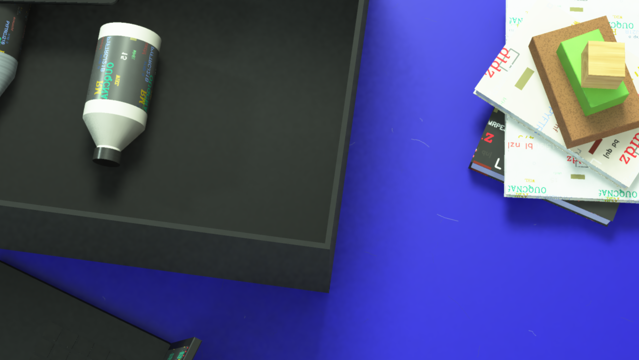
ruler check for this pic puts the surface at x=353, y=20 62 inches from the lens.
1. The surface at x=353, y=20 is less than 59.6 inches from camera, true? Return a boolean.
false
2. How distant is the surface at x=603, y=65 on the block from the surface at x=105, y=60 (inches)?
around 23.7 inches
